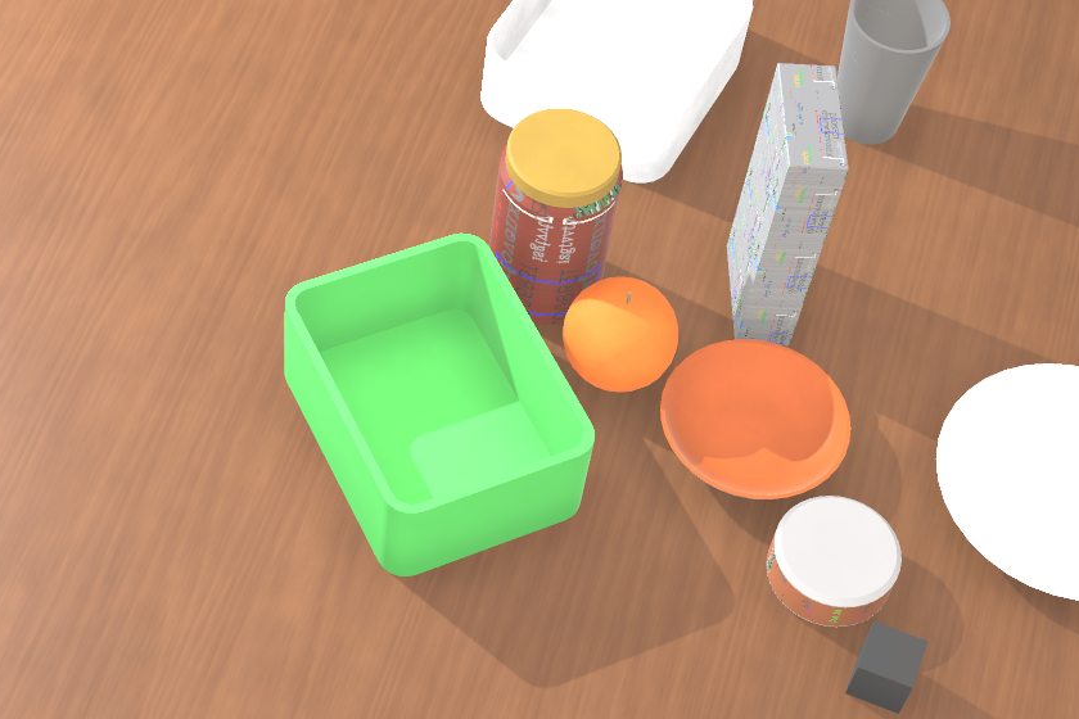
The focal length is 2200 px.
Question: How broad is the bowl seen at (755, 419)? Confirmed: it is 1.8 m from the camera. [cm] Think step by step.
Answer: Depth ~ 180.0 cm, as given
Endpoints: (662, 419), (849, 419)
Size in the image = 849 - 662 = 187 px
Physical size = depth * size in the image / focal length = 180.0 * 187 / 2200 = 15.3 cm
